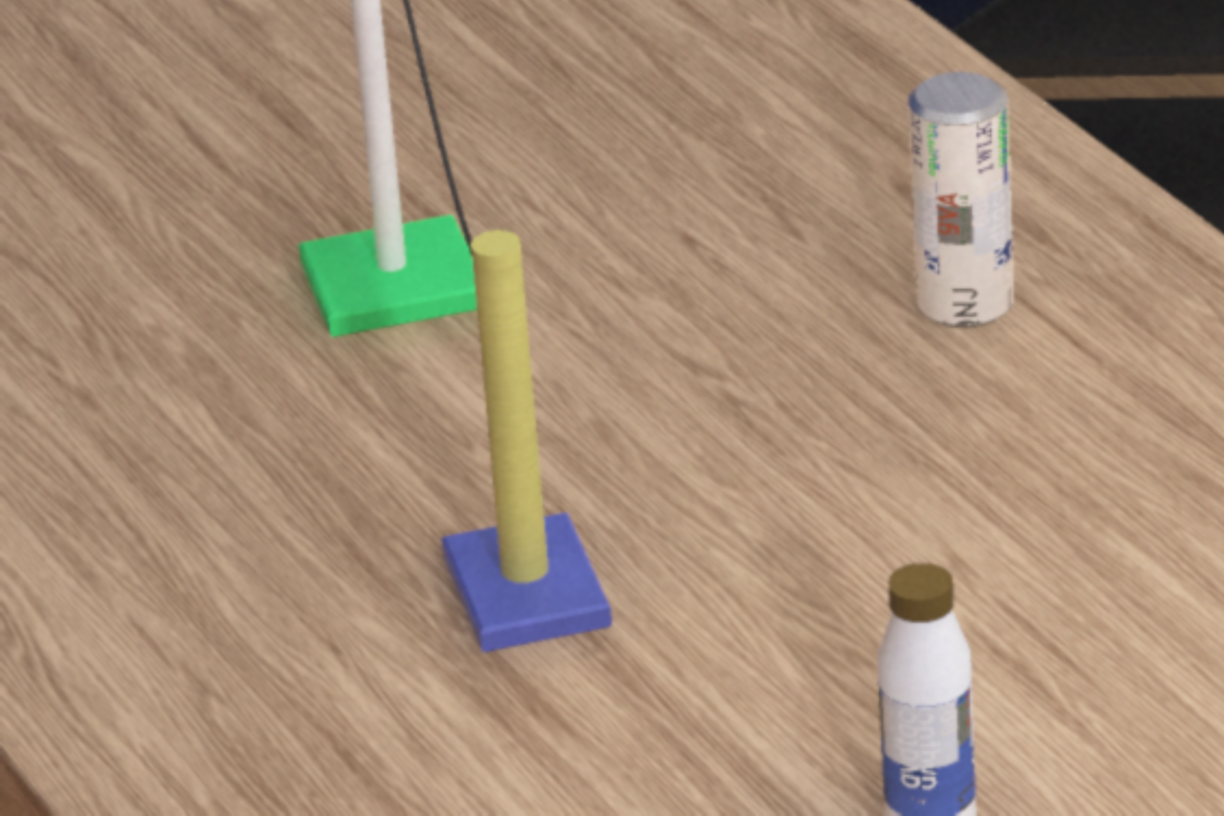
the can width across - 0.05m
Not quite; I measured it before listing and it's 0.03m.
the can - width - 0.03m
